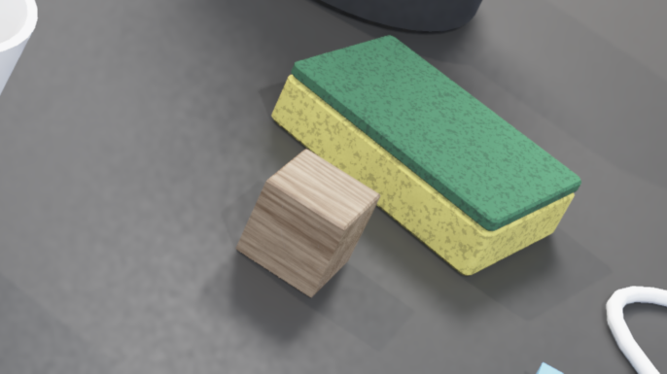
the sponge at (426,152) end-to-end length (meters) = 0.122
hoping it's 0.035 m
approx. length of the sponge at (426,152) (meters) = 0.122
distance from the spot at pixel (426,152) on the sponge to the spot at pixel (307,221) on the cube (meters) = 0.087
